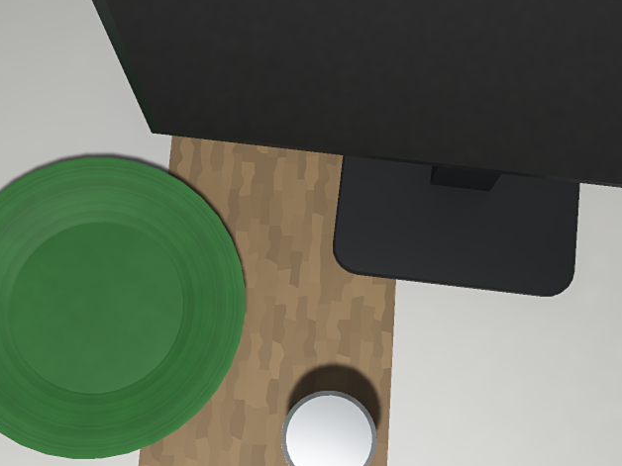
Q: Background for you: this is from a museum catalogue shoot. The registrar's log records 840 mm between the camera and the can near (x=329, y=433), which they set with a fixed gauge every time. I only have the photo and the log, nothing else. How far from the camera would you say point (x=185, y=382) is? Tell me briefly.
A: The distance from the camera to point (x=185, y=382) is 951 mm.
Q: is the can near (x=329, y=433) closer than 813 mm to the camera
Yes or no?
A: No
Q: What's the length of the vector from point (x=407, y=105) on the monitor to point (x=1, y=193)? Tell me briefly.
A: Point (x=407, y=105) on the monitor and point (x=1, y=193) are 434 mm apart.
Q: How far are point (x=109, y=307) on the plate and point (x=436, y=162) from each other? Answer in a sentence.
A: Measured in 3D, the distance from point (x=109, y=307) on the plate to point (x=436, y=162) is 342 mm.
